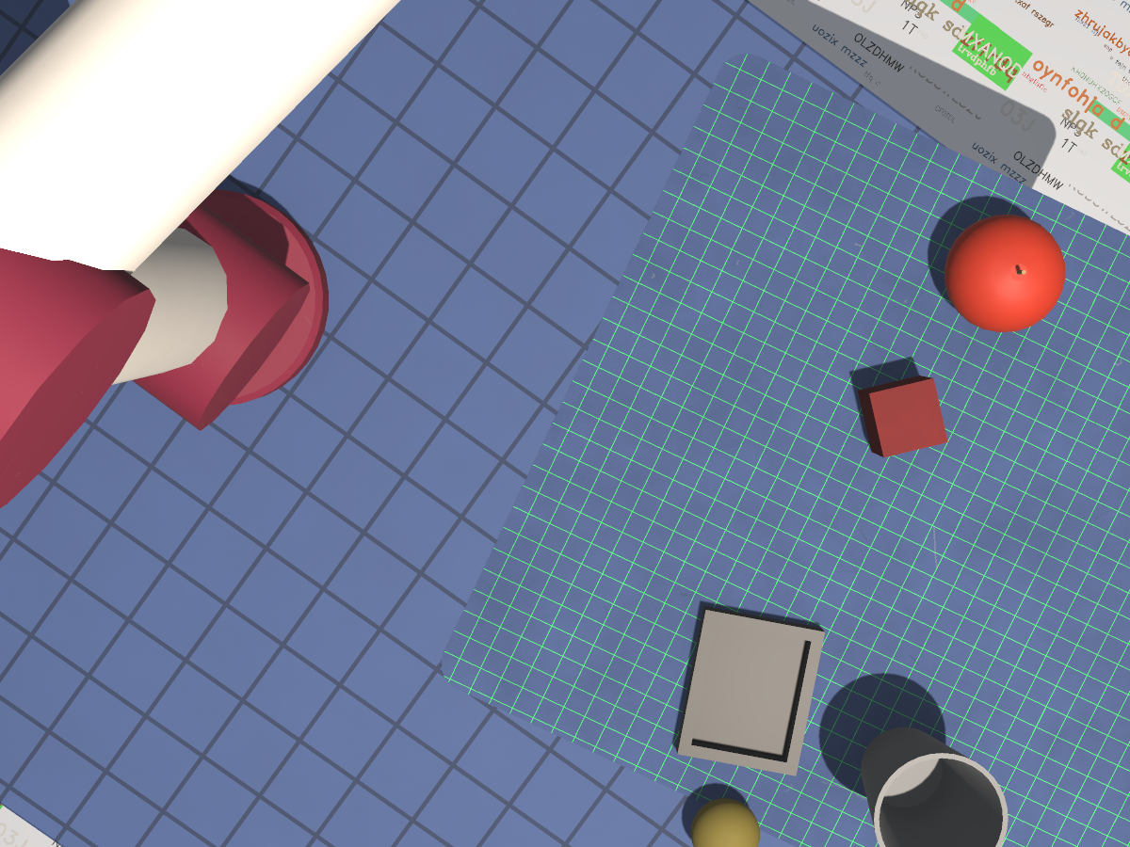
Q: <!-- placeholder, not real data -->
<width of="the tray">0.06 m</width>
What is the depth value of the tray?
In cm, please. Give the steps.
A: Physical size: about 7.7 cm
Edge pixels: (689, 679), (810, 703)
Apparent size = sqrt((810 - 689)^2 + (703 - 679)^2) = 123 px
Focal length: about 1710 px
Distance from the camera = focal length * physical size / apparent size = 1710 * 7.7 / 123 = 107.0 cm
